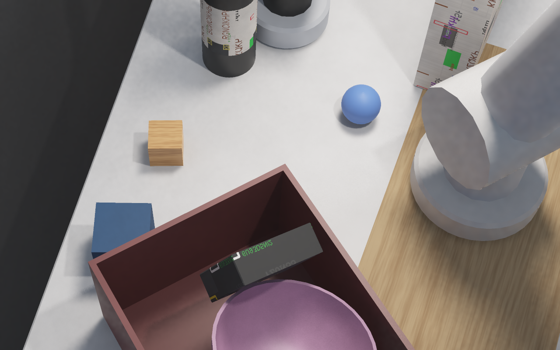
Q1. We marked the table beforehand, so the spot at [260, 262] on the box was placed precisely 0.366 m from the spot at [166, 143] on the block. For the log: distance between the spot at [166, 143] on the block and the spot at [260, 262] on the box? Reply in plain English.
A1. The distance from the spot at [166, 143] on the block to the spot at [260, 262] on the box is 0.366 m.

